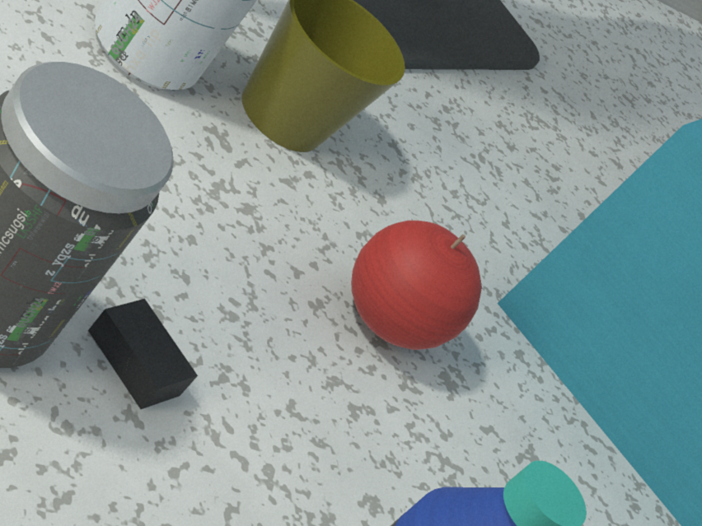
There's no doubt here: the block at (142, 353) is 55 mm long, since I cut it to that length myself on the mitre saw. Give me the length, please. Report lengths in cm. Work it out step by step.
Actual size = 5.5 cm (your figure)
There's nothing to calculate: the length is 5.5 cm.
